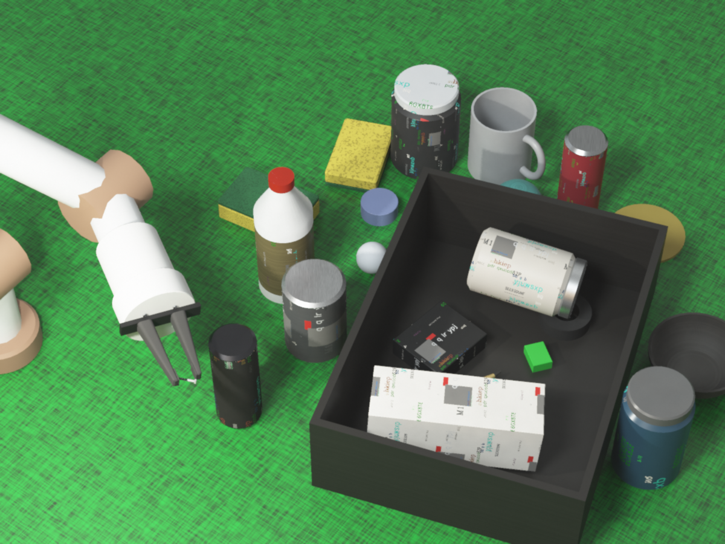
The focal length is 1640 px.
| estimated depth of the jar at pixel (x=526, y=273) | 1.9 metres |
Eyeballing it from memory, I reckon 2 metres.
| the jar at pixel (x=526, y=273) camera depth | 1.9 metres |
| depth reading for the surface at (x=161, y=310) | 1.8 metres |
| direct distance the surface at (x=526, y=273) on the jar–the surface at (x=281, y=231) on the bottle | 0.3 metres |
